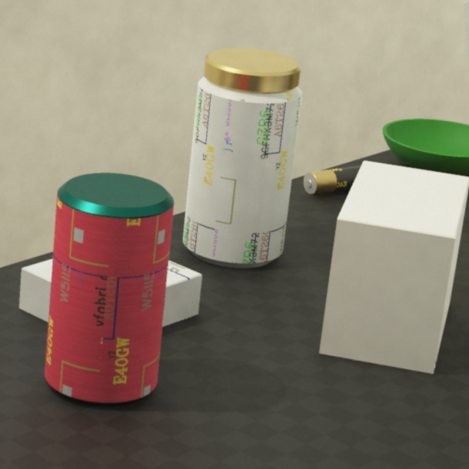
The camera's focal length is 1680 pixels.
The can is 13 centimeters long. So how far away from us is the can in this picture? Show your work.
True size = 13.0 cm (as stated)
Endpoints: (101, 406), (117, 173)
Size in pixels = sqrt((117 - 101)**2 + (406 - 173)**2) = 234 px
Depth = focal length * true size / size in pixels = 1680 * 13.0 / 234 = 93.3 cm
